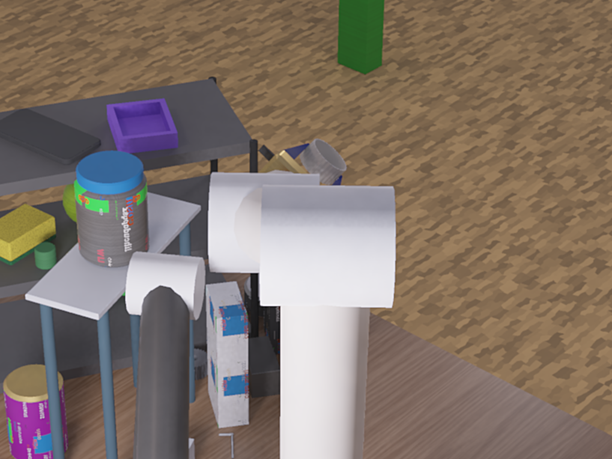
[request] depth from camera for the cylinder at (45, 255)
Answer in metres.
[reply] 2.28 m
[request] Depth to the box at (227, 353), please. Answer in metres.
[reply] 2.23 m
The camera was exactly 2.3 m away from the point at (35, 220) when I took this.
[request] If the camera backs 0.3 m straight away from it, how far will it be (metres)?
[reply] 2.6 m
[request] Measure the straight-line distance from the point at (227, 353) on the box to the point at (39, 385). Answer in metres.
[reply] 0.23 m
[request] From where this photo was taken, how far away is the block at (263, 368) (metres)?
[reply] 2.3 m
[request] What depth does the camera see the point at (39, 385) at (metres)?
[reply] 2.16 m
